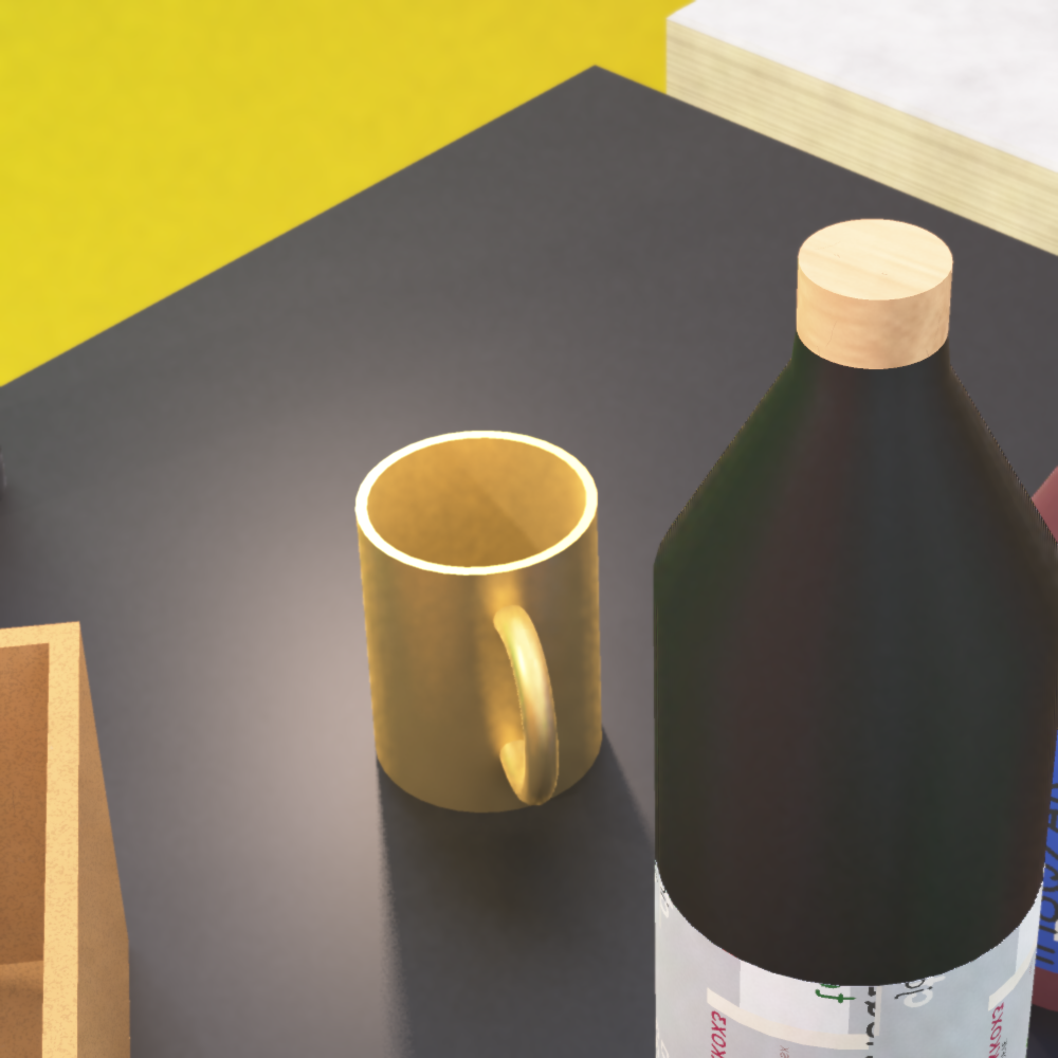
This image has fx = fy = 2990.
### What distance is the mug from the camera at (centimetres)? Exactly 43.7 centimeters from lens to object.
You said it's 43.7 centimeters.

